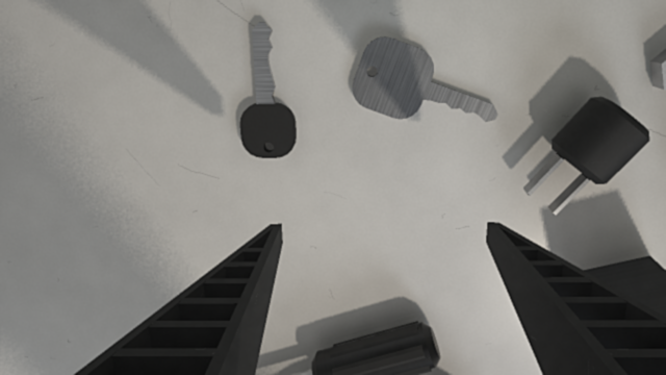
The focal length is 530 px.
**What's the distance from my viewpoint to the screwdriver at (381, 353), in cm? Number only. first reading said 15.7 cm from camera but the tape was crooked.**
22.3

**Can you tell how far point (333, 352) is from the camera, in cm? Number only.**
22.9

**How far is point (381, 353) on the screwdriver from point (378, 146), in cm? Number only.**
8.6

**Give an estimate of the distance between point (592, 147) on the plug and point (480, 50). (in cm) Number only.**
5.2

